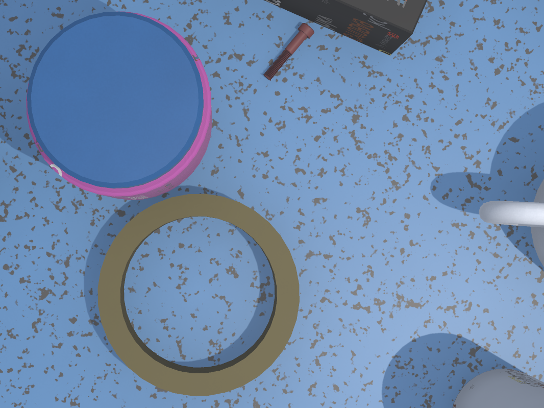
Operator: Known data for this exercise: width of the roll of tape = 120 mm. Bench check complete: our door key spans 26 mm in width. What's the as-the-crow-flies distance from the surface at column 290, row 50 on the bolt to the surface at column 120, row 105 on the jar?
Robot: 168 mm
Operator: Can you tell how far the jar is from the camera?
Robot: It's 622 mm away.
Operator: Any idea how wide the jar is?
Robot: 96 mm
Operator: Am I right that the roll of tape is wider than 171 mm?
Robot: no
